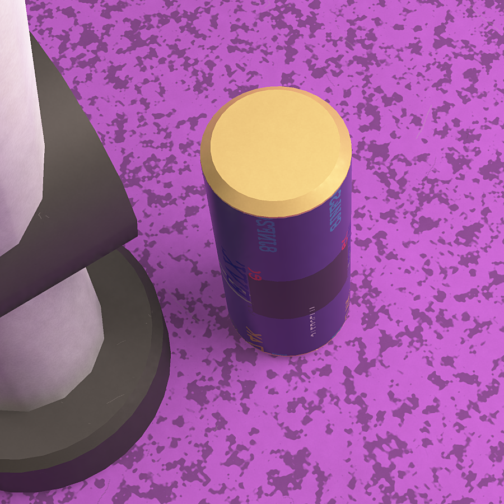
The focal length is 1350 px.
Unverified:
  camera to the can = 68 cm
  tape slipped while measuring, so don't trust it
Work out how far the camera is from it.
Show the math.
Physical span ≈ 5.1 cm
Endpoints: (211, 221), (350, 221)
Span in pixels = 350 - 211 = 139 px
Distance from the camera = focal length * physical span / span in pixels = 1350 * 5.1 / 139 = 49.5 cm
